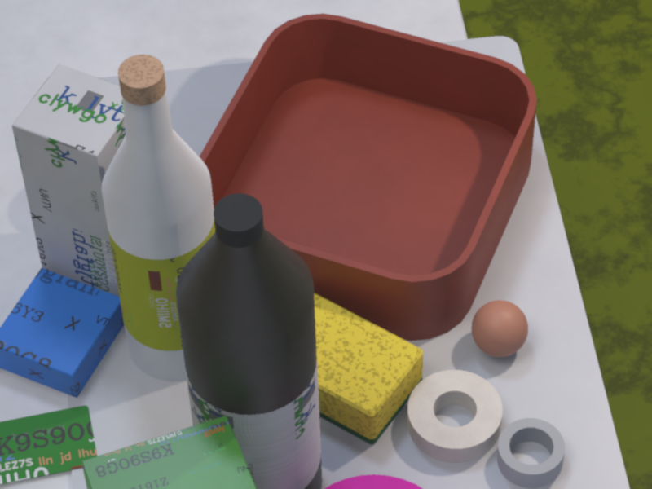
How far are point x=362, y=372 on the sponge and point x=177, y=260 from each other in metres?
roughly 0.17 m
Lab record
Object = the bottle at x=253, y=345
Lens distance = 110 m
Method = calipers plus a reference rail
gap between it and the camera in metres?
It looks closer to 1.28 m, so I'd double-check that 110 m.
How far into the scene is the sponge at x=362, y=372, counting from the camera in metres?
roughly 1.49 m
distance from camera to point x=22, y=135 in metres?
roughly 1.46 m
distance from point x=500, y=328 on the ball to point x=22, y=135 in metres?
roughly 0.38 m
